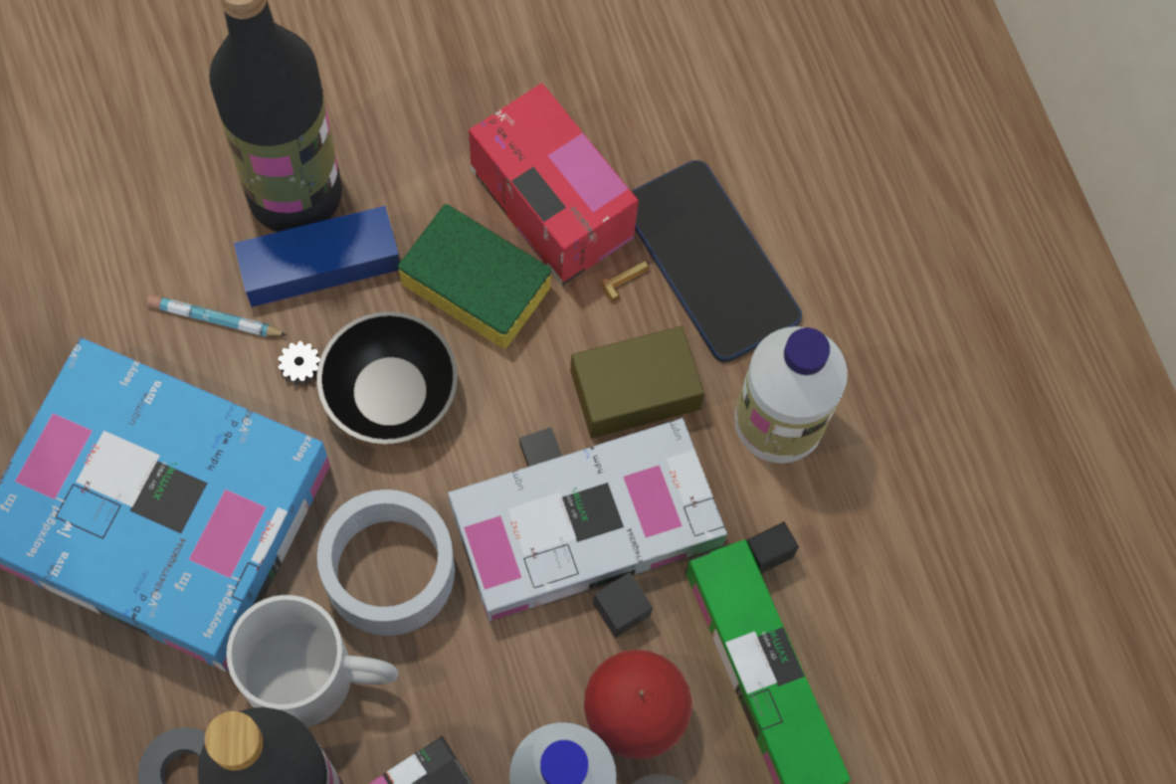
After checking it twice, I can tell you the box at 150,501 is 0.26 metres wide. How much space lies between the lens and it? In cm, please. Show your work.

Actual span = 26.0 cm (your figure)
Opposite edges: (22, 441), (282, 560)
Apparent span = sqrt((282 - 22)^2 + (560 - 441)^2) = 286 px
Focal length: about 1880 px
Distance = focal length * actual span / apparent span = 1880 * 26.0 / 286 = 170.9 cm
